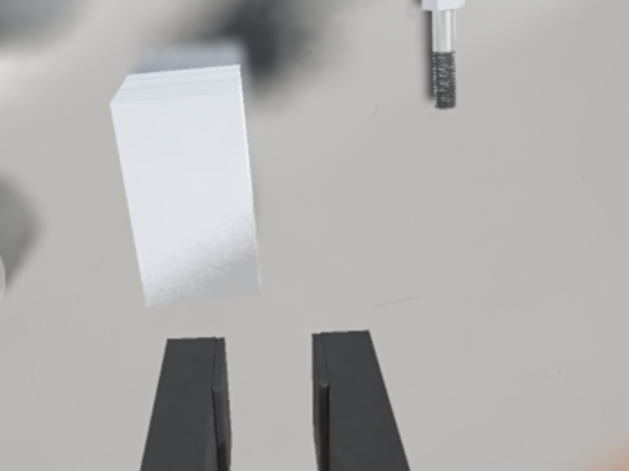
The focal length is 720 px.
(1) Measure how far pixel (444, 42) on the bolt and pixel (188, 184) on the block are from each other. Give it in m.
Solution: About 0.099 m
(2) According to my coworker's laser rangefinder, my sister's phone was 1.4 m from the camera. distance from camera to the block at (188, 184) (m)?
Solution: About 0.225 m
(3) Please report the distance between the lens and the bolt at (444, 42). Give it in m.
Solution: About 0.244 m
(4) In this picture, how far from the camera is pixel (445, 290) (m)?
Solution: About 0.297 m
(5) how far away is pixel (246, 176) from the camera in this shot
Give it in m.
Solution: About 0.225 m
